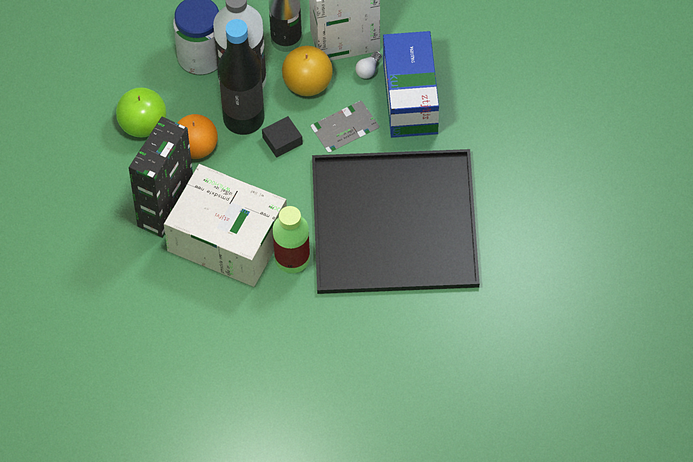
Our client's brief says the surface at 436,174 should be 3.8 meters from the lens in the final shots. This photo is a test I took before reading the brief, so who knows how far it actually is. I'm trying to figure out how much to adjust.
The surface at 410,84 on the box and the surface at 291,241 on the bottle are 0.3 meters apart.
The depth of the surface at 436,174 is 4 meters.
